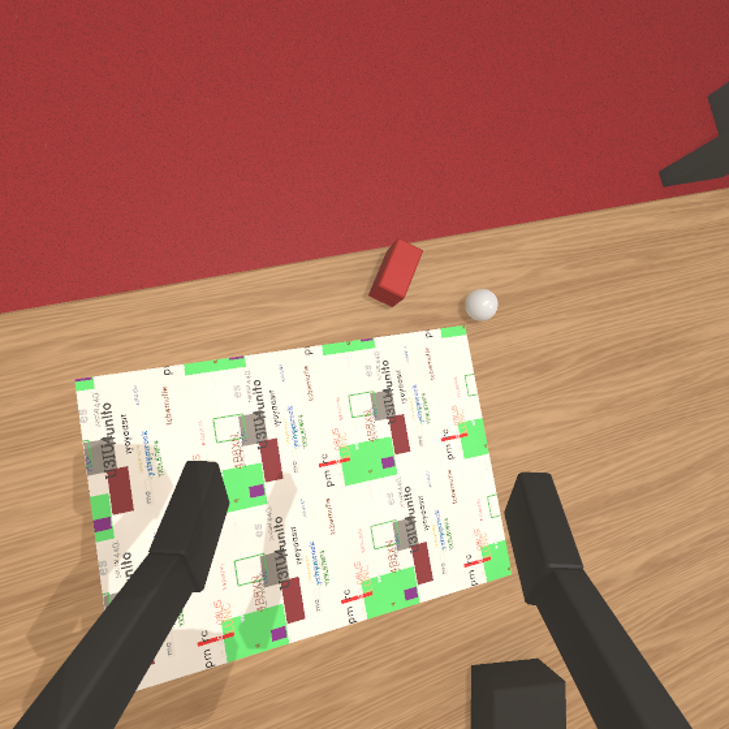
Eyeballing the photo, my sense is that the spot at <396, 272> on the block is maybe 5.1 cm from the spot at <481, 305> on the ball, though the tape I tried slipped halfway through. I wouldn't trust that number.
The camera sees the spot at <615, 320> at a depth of 42.6 cm.
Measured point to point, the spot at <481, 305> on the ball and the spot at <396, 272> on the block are 7.7 cm apart.
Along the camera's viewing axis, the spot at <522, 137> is 127.1 cm out.
